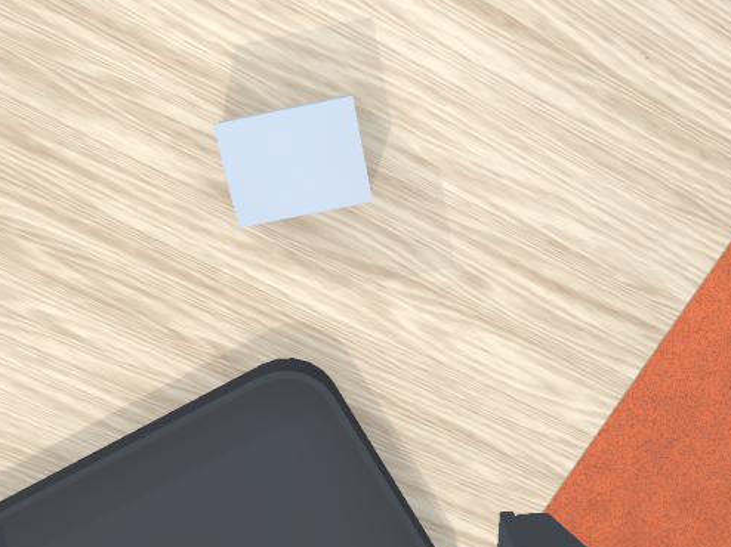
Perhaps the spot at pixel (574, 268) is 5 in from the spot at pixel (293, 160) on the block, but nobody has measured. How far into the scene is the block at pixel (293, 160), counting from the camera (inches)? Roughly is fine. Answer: about 12 in
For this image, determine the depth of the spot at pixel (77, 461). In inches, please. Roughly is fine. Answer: about 14 in
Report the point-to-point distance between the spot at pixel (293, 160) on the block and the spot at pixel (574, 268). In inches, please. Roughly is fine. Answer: about 6 in
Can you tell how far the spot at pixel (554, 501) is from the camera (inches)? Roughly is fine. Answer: about 53 in
